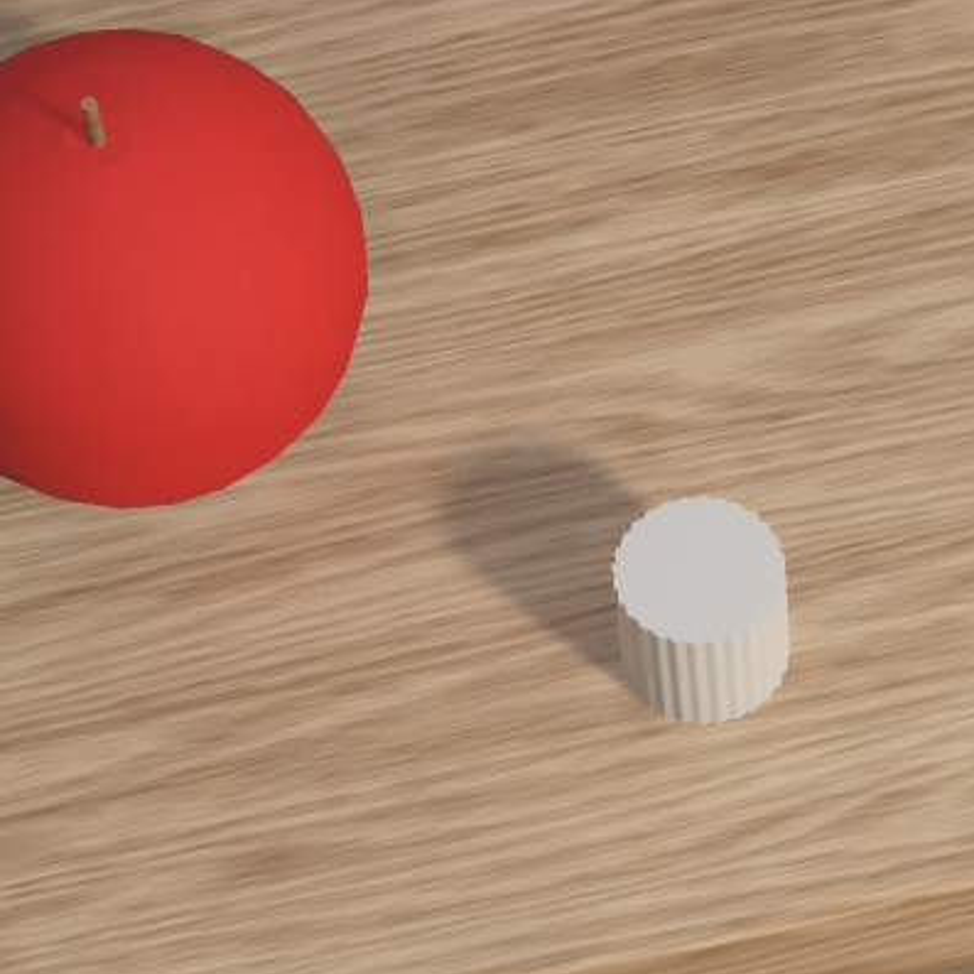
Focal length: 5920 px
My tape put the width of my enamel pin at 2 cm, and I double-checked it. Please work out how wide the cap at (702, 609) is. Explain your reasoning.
Depth ~ 94.2 cm
Edge pixels: (618, 615), (787, 605)
Span in the image = sqrt((787 - 618)**2 + (615 - 605)**2) = 169 px
Real span = depth * span in the image / focal length = 94.2 * 169 / 5920 = 2.7 cm
